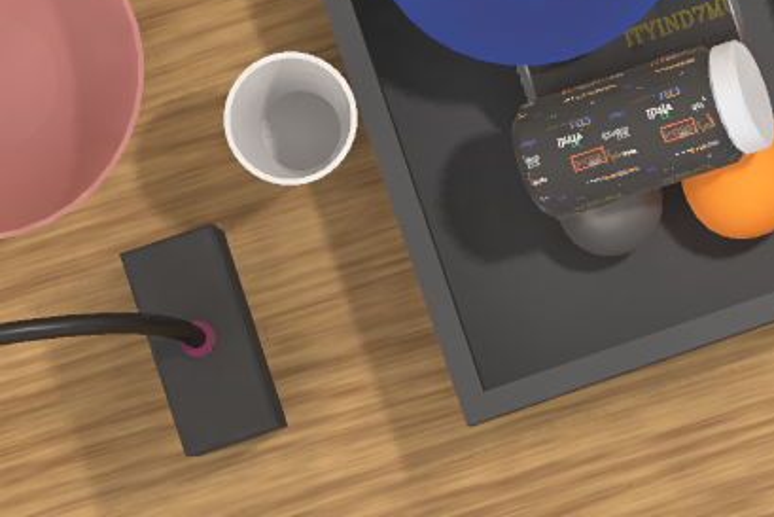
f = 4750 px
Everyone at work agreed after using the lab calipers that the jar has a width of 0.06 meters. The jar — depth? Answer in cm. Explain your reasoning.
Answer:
Actual size ~ 6.0 cm, as given
Opposite edges: (624, 72), (661, 186)
Size in the image = sqrt((661 - 624)**2 + (186 - 72)**2) = 120 px
Depth = focal length * actual size / size in the image = 4750 * 6.0 / 120 = 237.5 cm
